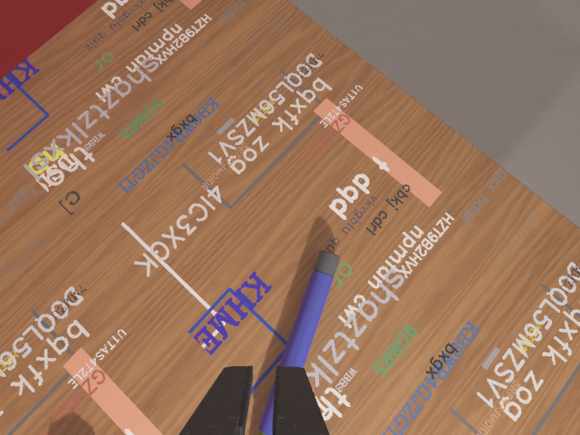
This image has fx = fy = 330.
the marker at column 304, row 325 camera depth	0.207 metres
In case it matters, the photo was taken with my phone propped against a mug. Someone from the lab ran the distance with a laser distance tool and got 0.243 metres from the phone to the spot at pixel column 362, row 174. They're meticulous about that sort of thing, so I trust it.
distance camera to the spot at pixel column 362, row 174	0.243 metres
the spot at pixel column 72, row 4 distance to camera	0.456 metres
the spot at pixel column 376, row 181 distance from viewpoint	0.242 metres
